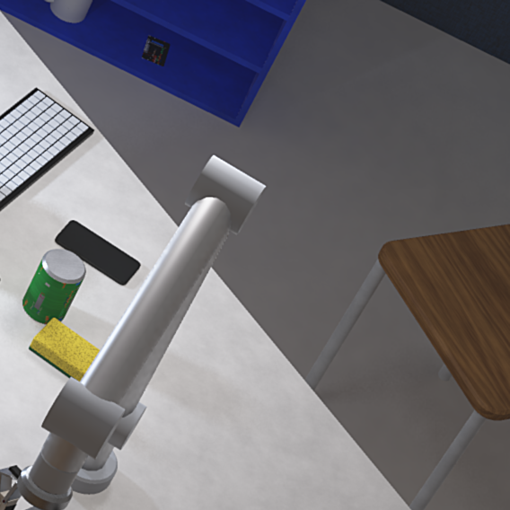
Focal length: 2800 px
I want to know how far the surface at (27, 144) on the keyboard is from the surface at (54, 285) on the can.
Approx. 0.41 meters.
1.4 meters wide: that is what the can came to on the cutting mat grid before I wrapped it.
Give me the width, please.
1.4 meters can't be right. It looks like about 0.07 meters.
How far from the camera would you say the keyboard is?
Approx. 4.77 meters.
